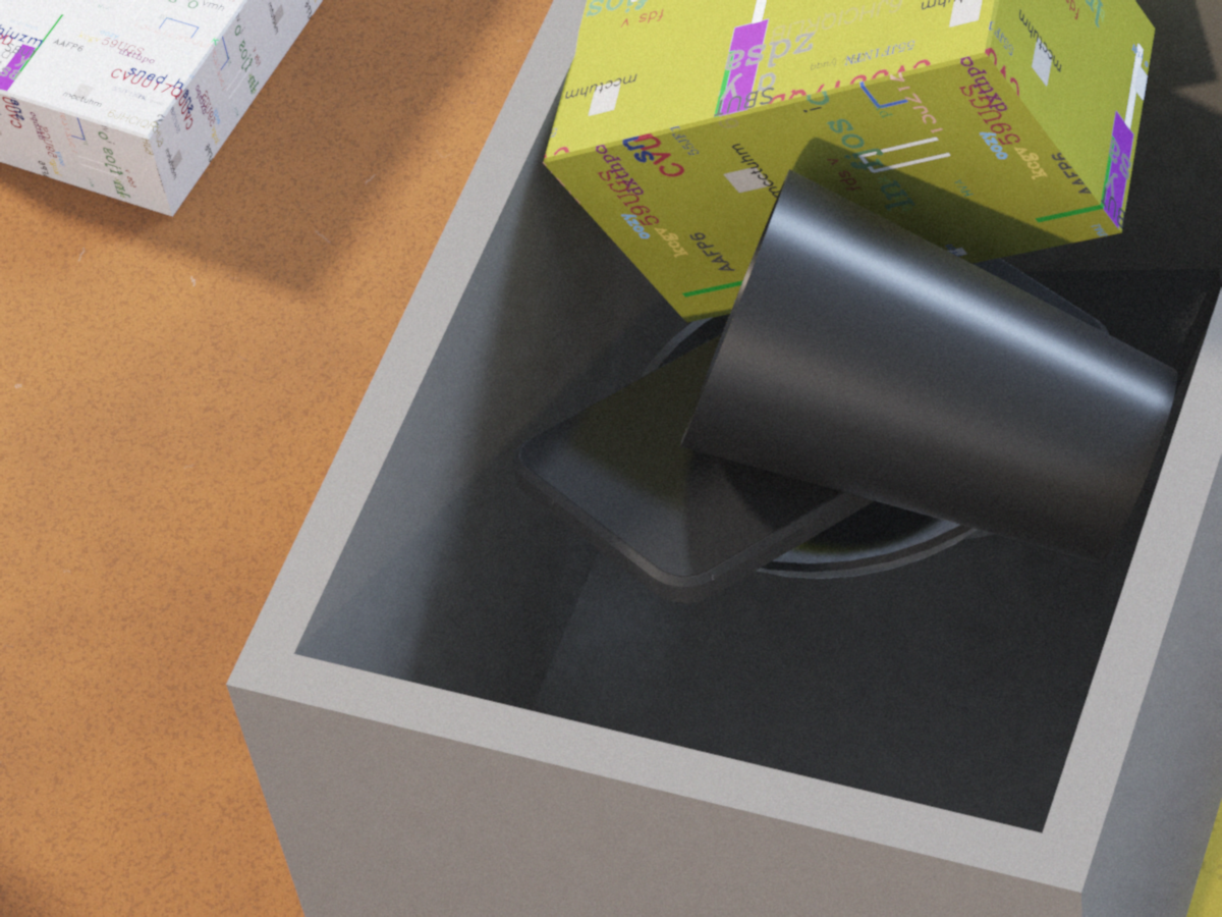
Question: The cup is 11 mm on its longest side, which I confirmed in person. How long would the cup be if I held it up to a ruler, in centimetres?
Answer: I think there's been a mix-up: it looks like 11 cm, not 11 mm.

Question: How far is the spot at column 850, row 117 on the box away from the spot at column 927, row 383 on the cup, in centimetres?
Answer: about 7 cm

